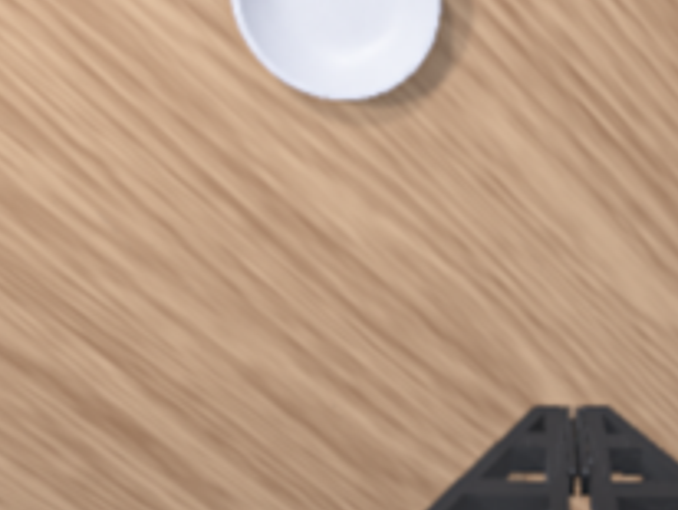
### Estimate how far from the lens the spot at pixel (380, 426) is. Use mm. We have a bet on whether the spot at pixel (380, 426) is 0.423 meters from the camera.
about 523 millimeters

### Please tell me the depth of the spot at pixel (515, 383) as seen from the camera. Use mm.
about 487 millimeters

